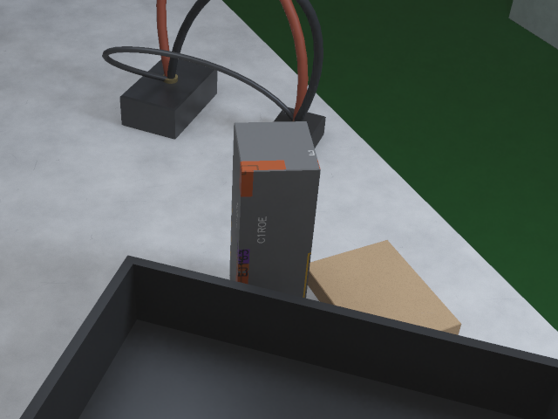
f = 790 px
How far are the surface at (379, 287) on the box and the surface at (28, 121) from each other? 52 centimeters
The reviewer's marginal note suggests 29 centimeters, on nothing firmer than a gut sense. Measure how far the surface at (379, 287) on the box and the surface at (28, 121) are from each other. 52 centimeters
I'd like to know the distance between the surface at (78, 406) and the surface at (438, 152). 192 centimeters
